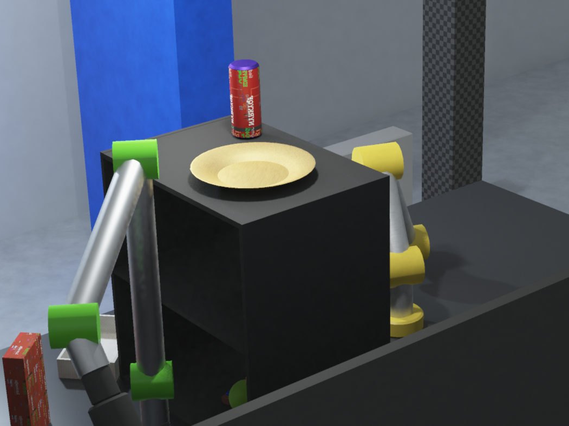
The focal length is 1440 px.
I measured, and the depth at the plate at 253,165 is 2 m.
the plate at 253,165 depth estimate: 2 m
